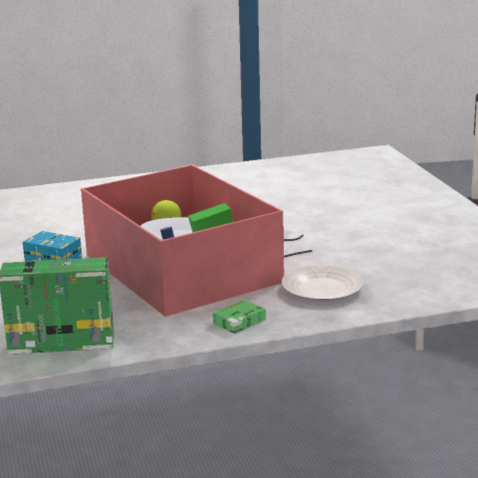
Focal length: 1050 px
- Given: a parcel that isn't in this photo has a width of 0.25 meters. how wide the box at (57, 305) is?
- around 0.21 meters
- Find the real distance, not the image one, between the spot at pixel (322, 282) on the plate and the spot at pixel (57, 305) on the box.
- around 0.61 meters
